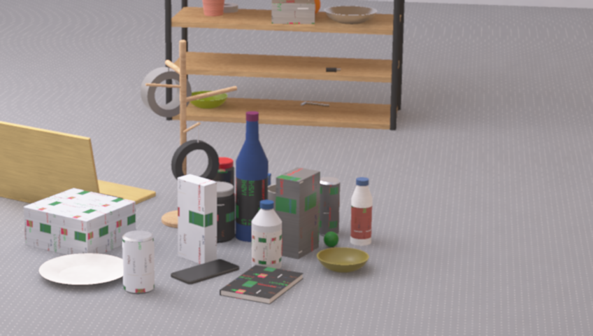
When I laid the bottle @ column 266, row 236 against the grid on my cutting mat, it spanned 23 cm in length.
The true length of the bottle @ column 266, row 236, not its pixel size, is 23 cm.
